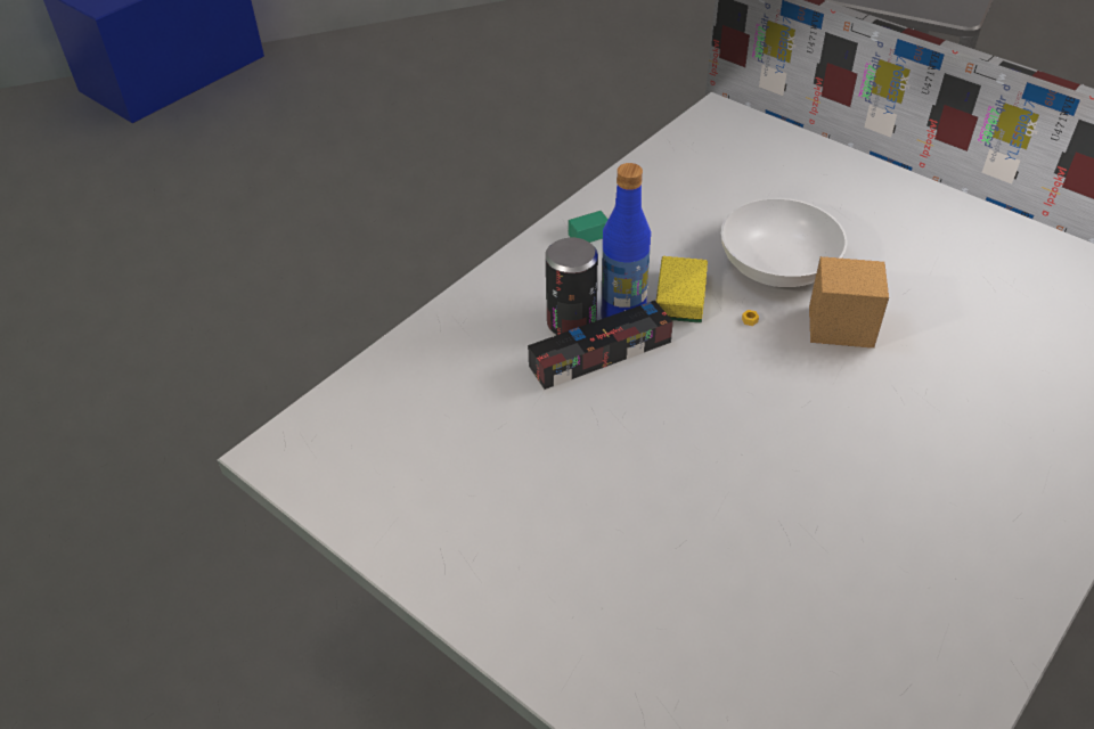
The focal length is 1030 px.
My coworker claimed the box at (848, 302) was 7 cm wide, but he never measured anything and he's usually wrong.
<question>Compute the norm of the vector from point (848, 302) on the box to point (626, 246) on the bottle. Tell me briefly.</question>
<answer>The distance is about 28 cm.</answer>
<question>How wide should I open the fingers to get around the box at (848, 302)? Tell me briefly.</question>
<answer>9 cm, roughly.</answer>
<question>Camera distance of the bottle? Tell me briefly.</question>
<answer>Looks like 126 cm.</answer>
